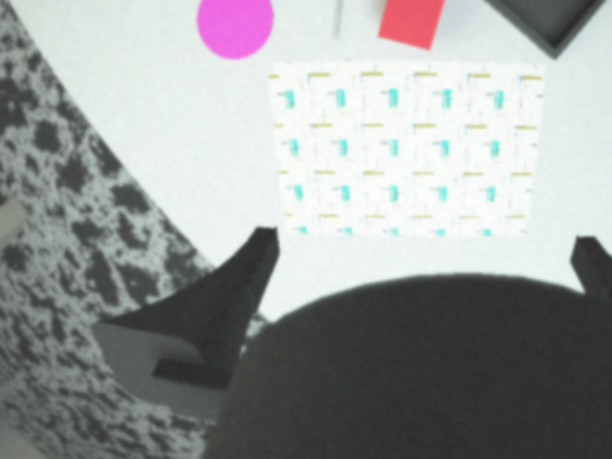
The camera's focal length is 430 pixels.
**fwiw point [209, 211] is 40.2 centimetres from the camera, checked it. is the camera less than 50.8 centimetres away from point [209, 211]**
yes

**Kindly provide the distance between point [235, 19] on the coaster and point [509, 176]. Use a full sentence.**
Taking depth into account, point [235, 19] on the coaster and point [509, 176] are 25.3 centimetres apart.

